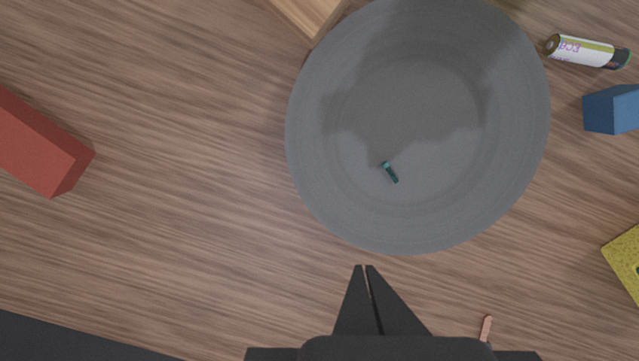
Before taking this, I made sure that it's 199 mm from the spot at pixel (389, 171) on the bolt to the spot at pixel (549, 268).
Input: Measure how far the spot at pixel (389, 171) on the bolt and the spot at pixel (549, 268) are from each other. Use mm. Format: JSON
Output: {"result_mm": 199}
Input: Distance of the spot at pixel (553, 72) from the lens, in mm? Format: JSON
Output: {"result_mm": 243}
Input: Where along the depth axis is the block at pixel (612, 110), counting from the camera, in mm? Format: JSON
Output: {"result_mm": 225}
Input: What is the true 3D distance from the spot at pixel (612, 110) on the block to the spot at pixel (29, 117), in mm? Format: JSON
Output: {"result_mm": 450}
